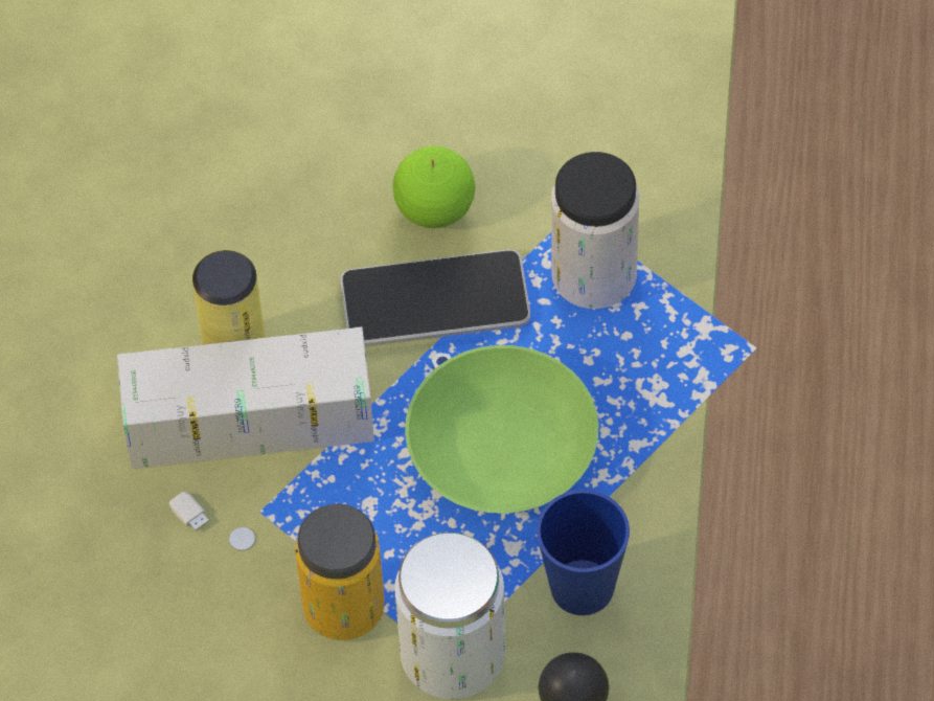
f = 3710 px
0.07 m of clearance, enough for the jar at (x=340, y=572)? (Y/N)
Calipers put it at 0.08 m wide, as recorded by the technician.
N
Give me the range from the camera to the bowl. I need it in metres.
3.76 m
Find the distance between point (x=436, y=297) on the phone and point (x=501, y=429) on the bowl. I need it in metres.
0.17 m
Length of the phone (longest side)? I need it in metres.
0.19 m
